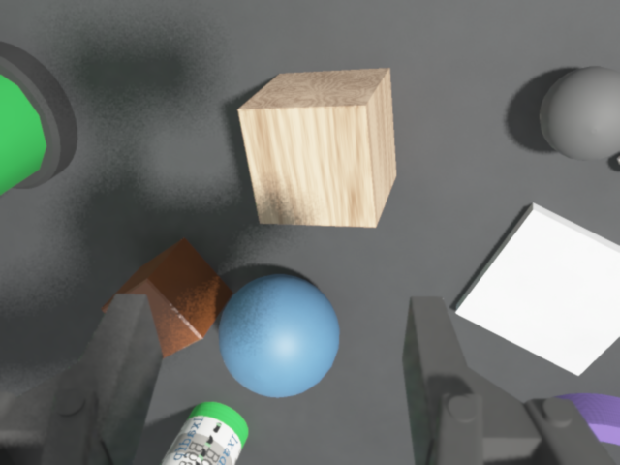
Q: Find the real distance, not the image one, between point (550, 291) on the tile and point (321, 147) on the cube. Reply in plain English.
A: The Euclidean distance from point (550, 291) on the tile to point (321, 147) on the cube measures 15.4 cm.
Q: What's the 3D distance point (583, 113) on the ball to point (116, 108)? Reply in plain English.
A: The straight-line distance between point (583, 113) on the ball and point (116, 108) is 25.1 cm.
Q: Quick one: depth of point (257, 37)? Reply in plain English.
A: The depth of point (257, 37) is 30 cm.
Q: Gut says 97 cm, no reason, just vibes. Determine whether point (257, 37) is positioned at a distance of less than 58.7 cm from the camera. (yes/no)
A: yes
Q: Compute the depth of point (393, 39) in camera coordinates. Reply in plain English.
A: The depth of point (393, 39) is 28.1 cm.
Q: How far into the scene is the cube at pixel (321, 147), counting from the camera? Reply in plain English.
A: The range from the camera to the cube at pixel (321, 147) is 25.6 cm.
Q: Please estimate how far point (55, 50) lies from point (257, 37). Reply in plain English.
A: Measured in 3D, the distance from point (55, 50) to point (257, 37) is 12.6 cm.
